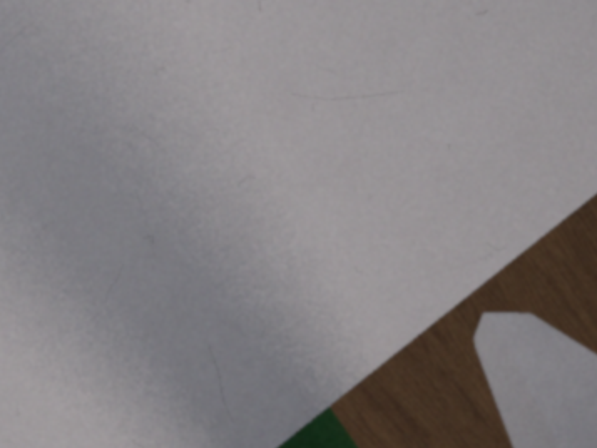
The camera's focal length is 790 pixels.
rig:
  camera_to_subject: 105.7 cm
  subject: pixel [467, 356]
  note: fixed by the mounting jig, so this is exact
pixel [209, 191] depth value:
28.4 cm
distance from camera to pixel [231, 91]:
27.5 cm
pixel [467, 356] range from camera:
105.7 cm
